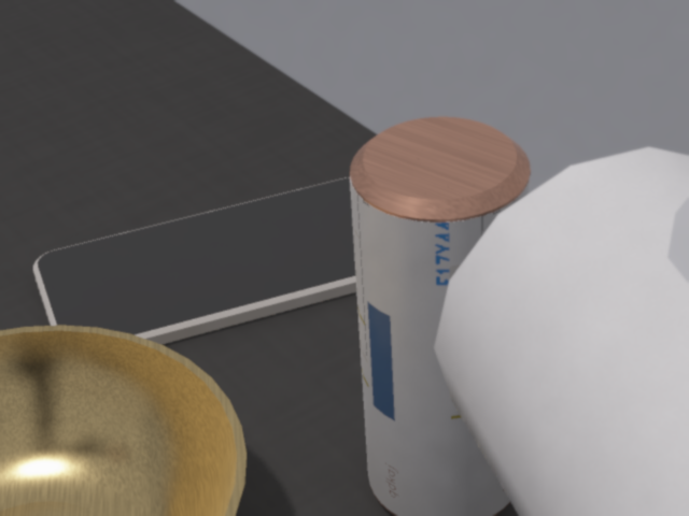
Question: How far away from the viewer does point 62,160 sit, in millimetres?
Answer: About 674 mm

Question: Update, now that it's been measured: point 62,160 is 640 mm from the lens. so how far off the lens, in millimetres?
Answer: 640 mm

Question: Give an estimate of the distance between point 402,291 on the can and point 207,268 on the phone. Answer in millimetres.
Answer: About 179 mm

